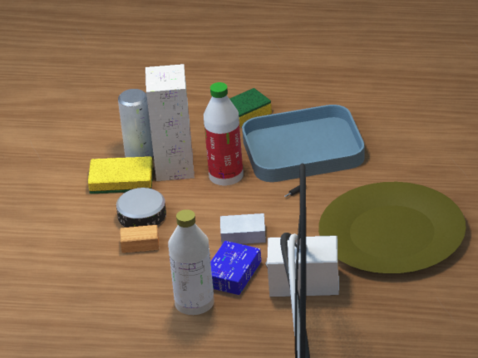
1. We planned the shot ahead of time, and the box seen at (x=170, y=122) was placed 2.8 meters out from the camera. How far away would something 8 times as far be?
22.4 meters
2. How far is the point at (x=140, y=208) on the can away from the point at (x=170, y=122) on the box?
around 0.14 meters
